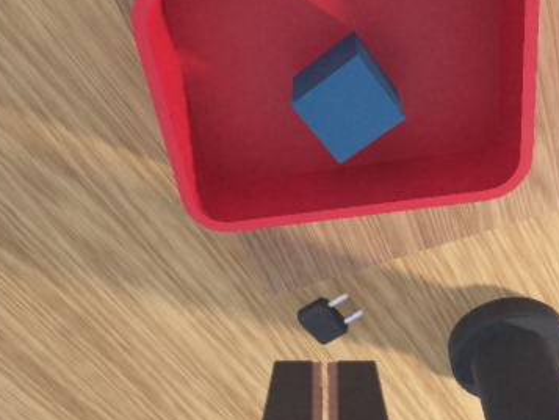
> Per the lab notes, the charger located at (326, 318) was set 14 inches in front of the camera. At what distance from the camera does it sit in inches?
14
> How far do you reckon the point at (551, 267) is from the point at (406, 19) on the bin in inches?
6
